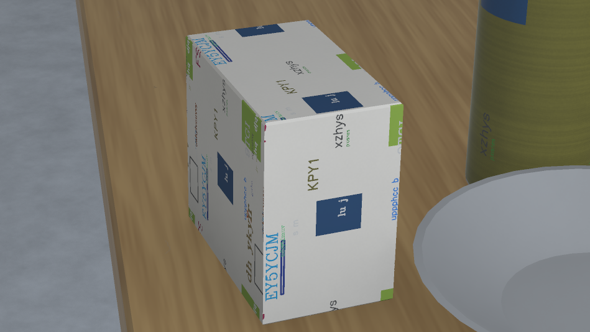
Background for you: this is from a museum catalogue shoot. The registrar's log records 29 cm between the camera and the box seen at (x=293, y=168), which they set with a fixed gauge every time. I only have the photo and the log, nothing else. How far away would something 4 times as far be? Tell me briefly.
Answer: Going by the figure you gave, it's 116 cm.
